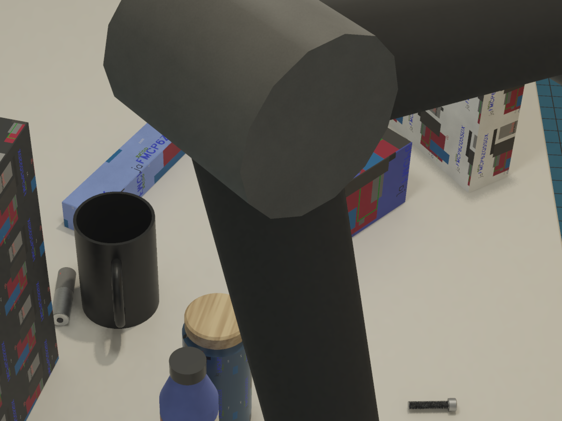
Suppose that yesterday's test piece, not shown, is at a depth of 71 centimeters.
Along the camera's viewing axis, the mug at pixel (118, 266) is 118 centimeters out.
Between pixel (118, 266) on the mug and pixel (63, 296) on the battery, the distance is 11 centimeters.
